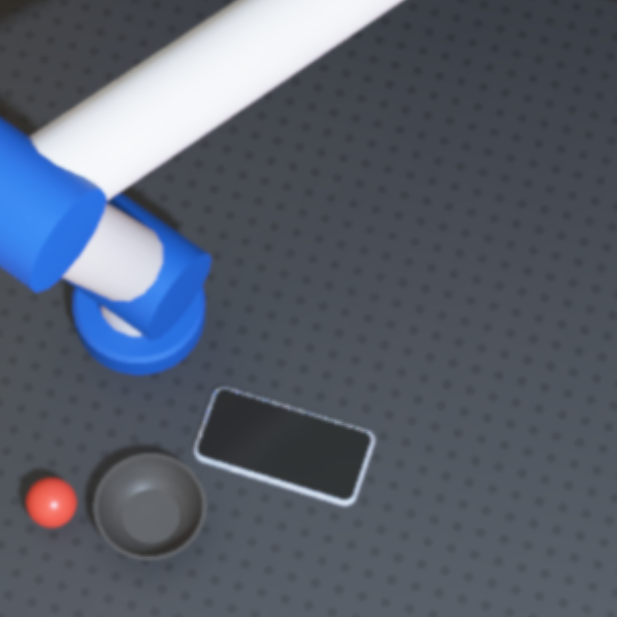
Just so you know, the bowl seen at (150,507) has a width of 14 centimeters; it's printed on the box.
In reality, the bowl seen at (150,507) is 14 centimeters wide.
